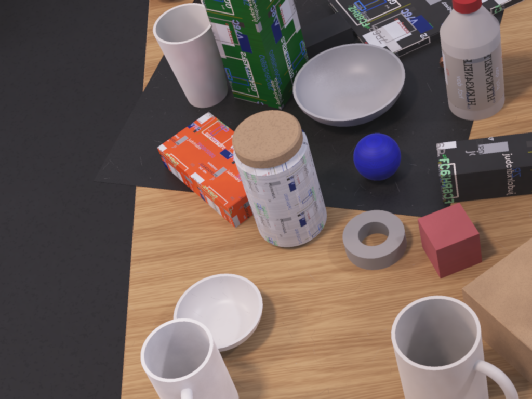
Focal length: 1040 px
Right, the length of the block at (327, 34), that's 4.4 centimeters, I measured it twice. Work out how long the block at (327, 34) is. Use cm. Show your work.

Actual size = 4.4 cm (your figure)
So the length is 4.4 cm.
